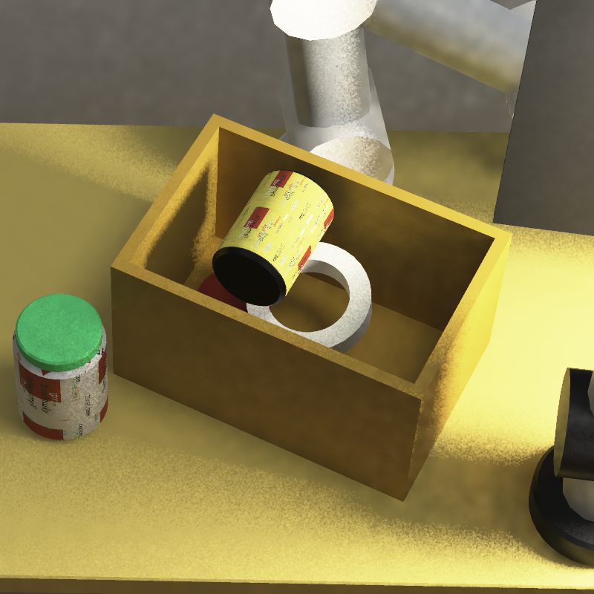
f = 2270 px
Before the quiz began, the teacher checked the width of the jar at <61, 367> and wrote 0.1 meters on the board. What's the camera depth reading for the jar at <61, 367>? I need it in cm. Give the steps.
True size ≈ 10.0 cm (as stated)
Opposite edges: (15, 368), (106, 365)
Size in pixels = √((106 - 15)² + (368 - 365)²) = 91 px
Distance = focal length · true size / size in pixels = 2270 · 10.0 / 91 = 249.5 cm
